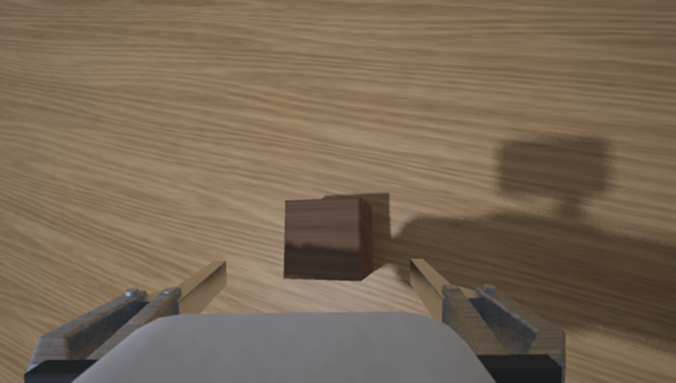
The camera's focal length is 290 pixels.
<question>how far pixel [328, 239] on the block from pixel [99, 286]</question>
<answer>289 mm</answer>
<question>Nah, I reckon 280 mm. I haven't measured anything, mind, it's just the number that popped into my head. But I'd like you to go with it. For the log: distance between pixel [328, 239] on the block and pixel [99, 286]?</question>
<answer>289 mm</answer>
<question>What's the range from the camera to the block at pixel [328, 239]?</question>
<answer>196 mm</answer>
